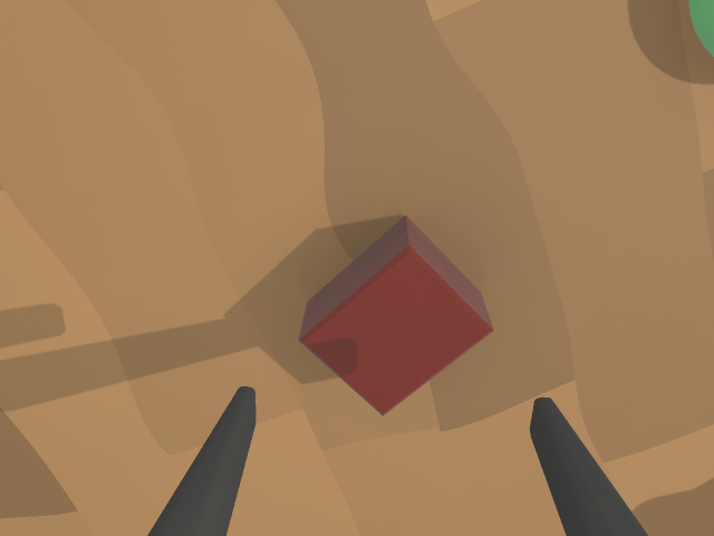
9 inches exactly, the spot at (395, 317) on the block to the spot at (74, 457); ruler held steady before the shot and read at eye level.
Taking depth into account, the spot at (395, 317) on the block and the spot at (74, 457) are 9 inches apart.
